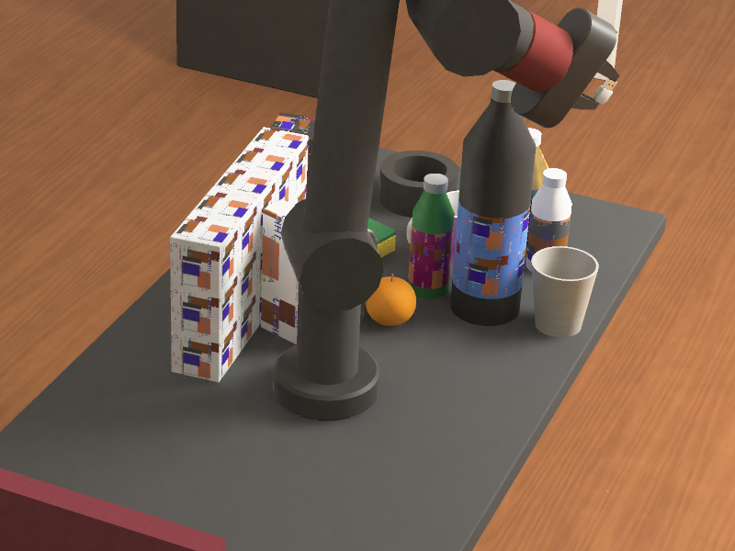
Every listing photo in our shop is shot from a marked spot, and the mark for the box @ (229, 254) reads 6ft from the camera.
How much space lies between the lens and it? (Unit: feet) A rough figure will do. 6ft.
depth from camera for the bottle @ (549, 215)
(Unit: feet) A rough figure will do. 7ft.
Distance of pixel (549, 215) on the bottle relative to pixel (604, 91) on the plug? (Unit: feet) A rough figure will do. 1ft.
